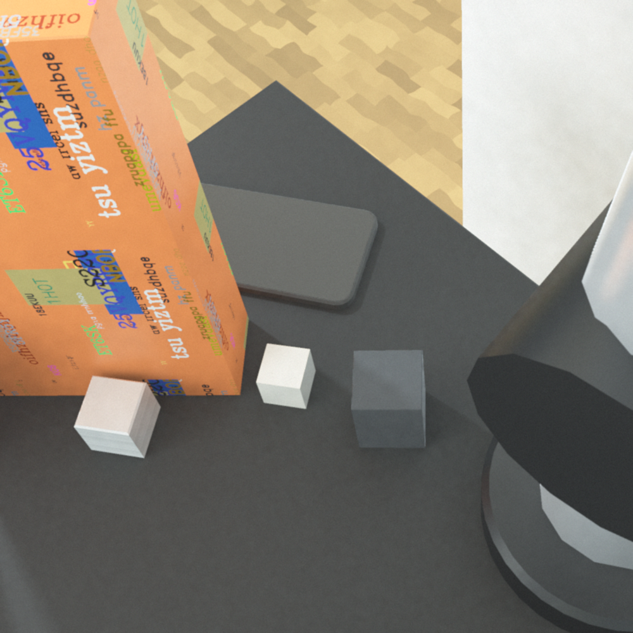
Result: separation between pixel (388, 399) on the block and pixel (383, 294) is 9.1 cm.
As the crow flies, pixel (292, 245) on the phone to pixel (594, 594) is 23.5 cm.
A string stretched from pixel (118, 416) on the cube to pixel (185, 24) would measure 134 cm.
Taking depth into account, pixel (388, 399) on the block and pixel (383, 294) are 9.1 cm apart.
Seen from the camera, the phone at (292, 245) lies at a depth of 53.2 cm.
